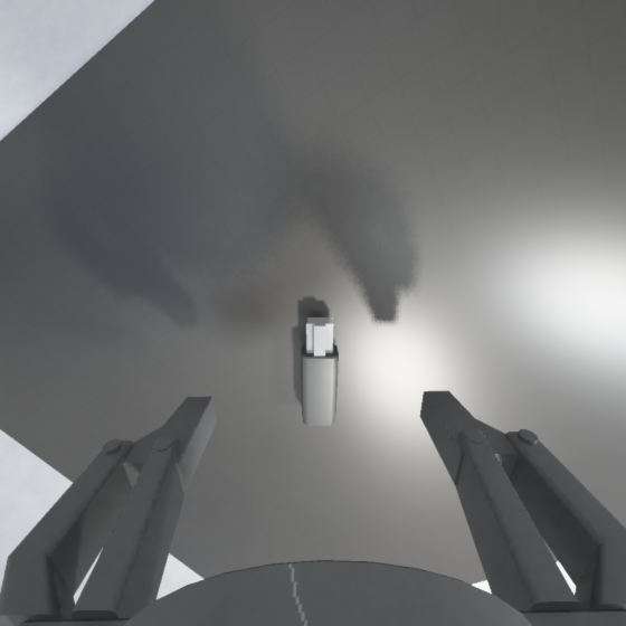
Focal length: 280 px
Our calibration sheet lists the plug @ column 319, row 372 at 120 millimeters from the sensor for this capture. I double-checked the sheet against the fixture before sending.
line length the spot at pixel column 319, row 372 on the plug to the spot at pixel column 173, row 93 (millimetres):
112
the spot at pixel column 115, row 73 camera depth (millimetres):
89
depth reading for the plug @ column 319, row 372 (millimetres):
120
